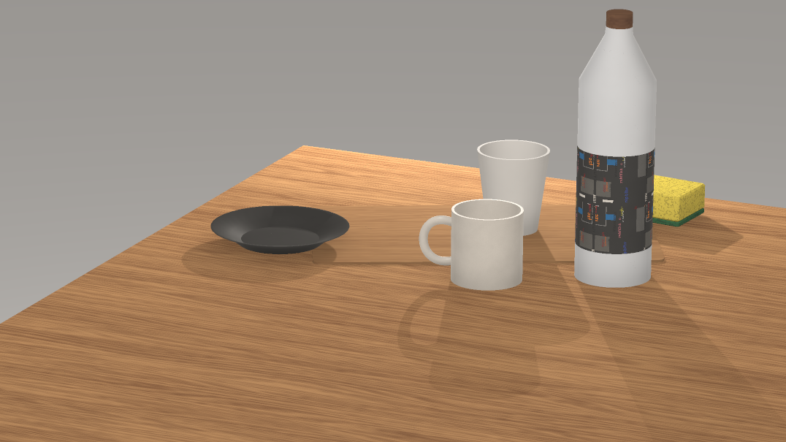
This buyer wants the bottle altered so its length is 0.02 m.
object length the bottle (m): 0.32
